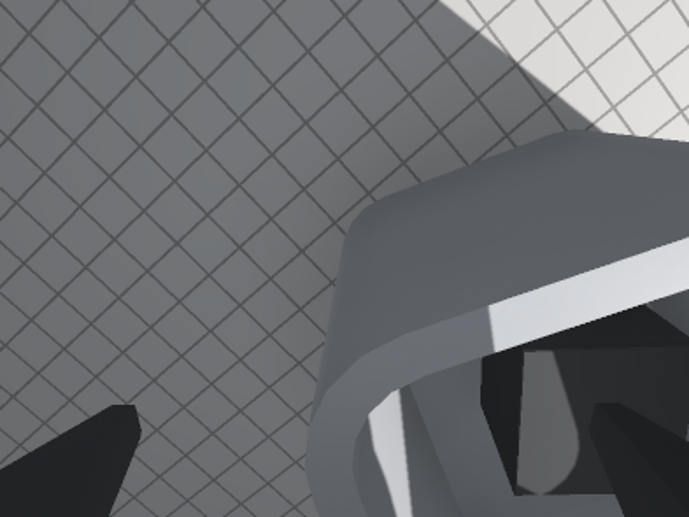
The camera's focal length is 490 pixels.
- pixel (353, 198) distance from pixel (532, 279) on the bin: 8.5 centimetres
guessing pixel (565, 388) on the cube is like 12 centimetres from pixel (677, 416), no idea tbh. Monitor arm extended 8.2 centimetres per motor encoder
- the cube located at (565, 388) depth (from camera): 10.5 centimetres
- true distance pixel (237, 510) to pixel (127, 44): 14.6 centimetres
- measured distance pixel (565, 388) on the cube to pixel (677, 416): 2.6 centimetres
